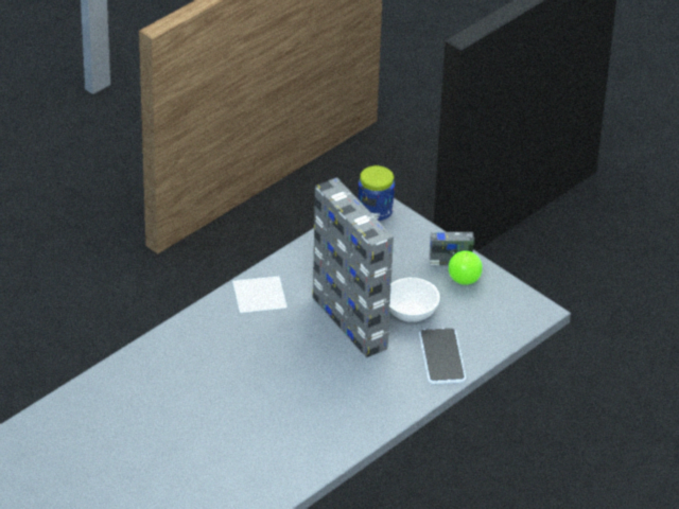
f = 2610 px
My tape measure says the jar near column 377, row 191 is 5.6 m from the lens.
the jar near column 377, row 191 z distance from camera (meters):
5.6
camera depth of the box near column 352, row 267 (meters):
5.24
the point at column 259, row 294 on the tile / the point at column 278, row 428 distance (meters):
0.4
